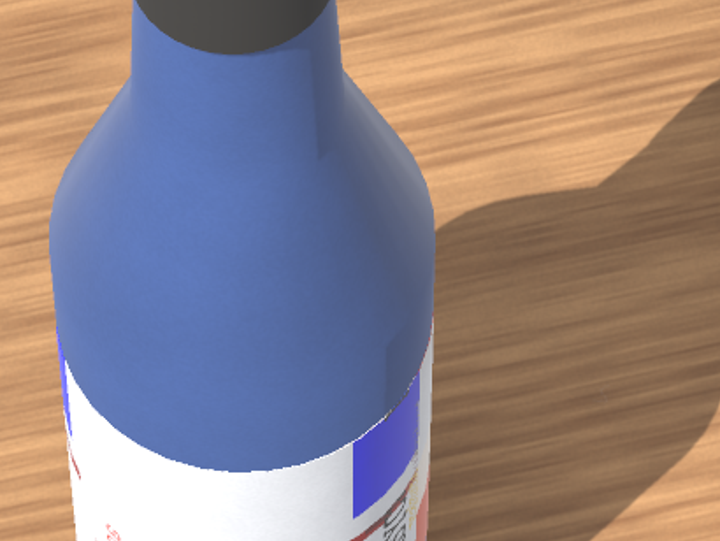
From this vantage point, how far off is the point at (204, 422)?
around 807 mm
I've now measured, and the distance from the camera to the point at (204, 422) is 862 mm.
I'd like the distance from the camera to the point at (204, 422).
862 mm
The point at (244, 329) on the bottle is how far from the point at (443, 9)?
around 234 mm
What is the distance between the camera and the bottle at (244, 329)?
around 845 mm
